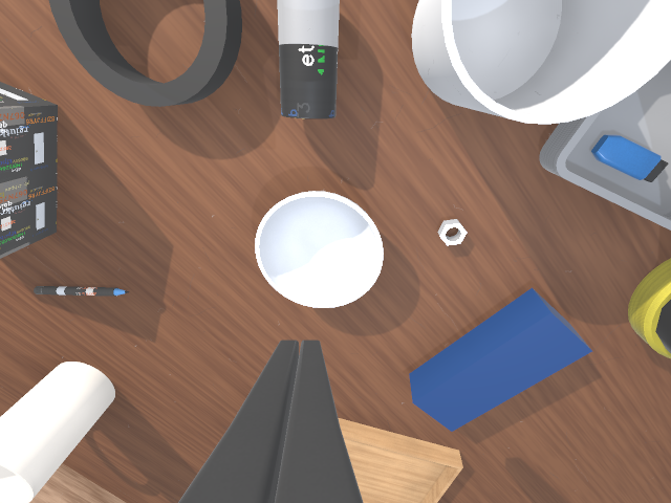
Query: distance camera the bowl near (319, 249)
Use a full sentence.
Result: Relative to the camera, the bowl near (319, 249) sits at a depth of 10.3 inches.
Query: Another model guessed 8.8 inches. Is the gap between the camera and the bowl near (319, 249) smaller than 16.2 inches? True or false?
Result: true
